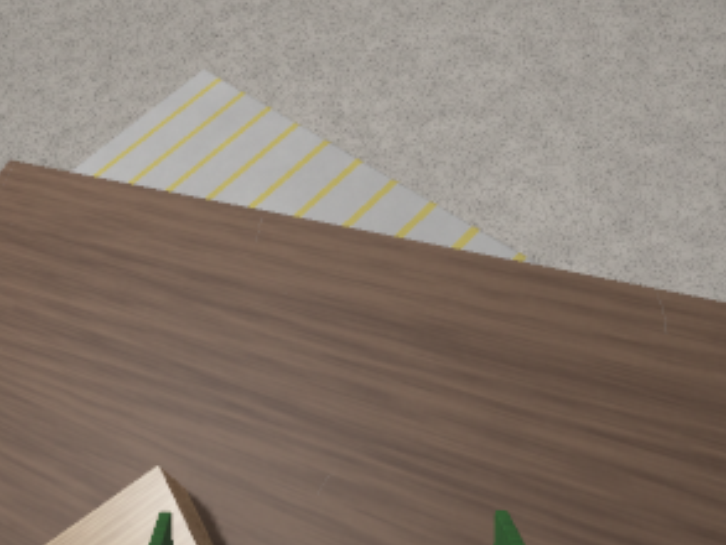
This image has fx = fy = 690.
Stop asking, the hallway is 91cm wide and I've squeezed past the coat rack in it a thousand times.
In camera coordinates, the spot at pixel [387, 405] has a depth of 31cm.
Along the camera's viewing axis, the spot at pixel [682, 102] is 161cm out.
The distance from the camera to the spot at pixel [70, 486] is 31cm.
